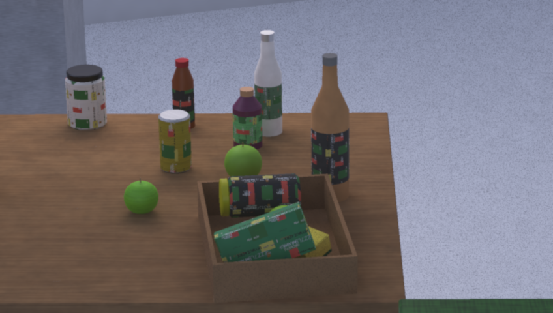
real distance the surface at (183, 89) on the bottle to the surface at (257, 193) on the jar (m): 0.61
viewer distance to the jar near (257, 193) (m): 3.43
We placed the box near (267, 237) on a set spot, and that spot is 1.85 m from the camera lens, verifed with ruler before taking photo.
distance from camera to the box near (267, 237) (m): 1.85
